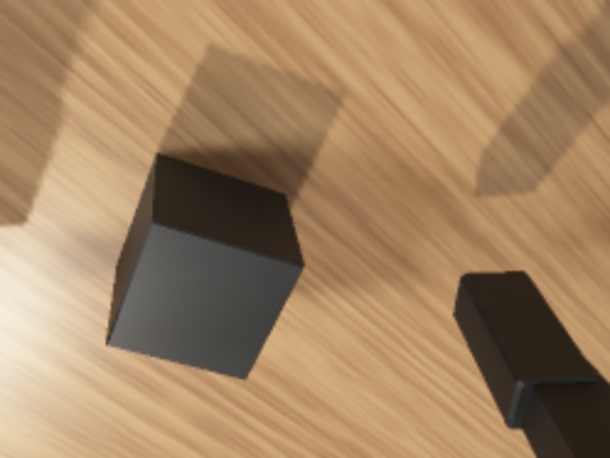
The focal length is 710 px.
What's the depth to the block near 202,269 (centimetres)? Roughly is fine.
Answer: 9
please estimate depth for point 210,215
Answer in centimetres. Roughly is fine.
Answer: 9
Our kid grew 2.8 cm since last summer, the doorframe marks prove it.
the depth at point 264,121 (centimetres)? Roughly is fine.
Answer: 10
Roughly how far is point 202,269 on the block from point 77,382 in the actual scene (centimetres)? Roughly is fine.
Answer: 5
